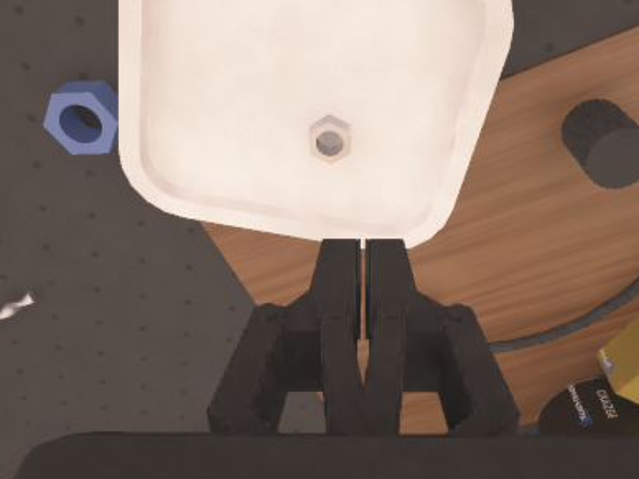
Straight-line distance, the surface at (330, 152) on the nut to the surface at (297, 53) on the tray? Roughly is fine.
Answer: 4 centimeters
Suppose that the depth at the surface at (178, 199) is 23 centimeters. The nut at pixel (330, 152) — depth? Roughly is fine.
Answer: 22 centimeters
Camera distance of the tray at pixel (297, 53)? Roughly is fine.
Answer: 20 centimeters
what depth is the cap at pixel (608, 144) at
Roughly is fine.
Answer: 19 centimeters
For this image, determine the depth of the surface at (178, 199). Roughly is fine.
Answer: 23 centimeters
